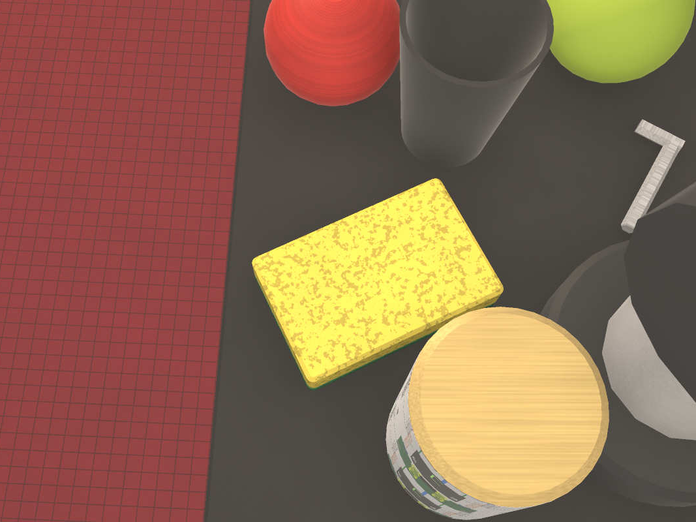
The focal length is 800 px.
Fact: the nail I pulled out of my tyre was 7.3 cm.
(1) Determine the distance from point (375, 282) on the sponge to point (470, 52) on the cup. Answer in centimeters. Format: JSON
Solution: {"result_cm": 13.6}
